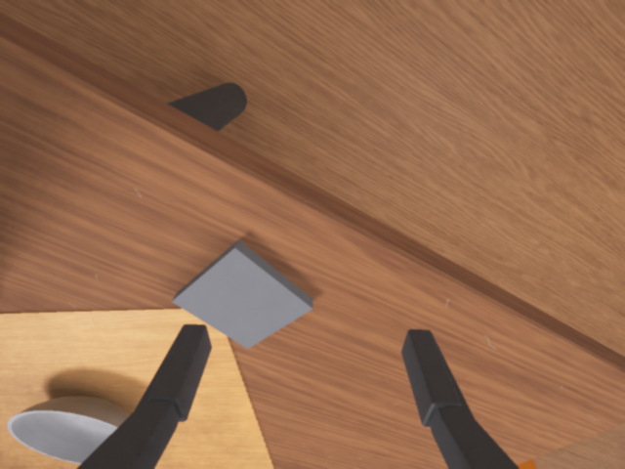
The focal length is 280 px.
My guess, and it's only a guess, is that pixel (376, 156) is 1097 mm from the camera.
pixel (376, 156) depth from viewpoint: 933 mm
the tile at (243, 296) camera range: 175 mm
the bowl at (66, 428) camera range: 277 mm
